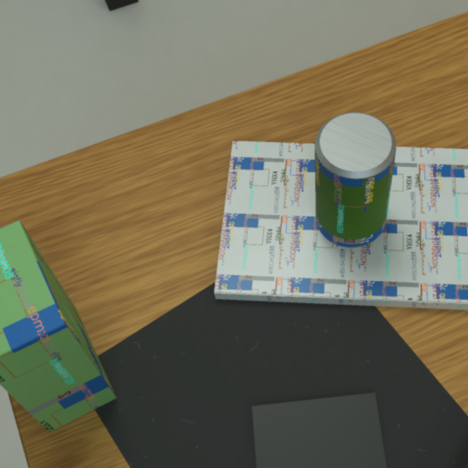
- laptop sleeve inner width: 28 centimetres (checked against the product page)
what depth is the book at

Approximately 73 centimetres.

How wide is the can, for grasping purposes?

Approximately 6.3 centimetres.

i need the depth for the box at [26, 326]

Approximately 55 centimetres.

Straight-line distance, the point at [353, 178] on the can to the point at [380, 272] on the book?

Approximately 12.3 centimetres.

